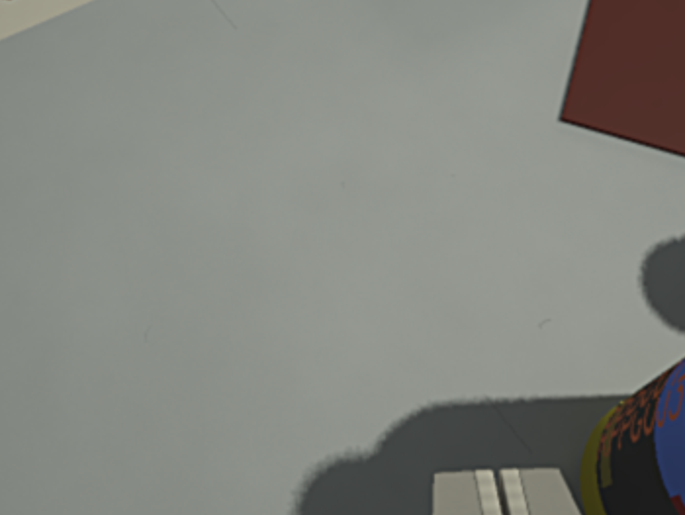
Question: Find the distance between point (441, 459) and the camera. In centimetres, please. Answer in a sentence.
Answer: Point (441, 459) sits about 23.1 centimetres away.

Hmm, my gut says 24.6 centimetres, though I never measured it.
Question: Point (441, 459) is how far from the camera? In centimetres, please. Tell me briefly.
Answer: 23.1 centimetres, roughly.

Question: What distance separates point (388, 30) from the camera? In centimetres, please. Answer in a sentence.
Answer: The camera is 28.7 centimetres from point (388, 30).

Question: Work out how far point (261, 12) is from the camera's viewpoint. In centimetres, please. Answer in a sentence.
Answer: Its depth is about 28.9 centimetres.

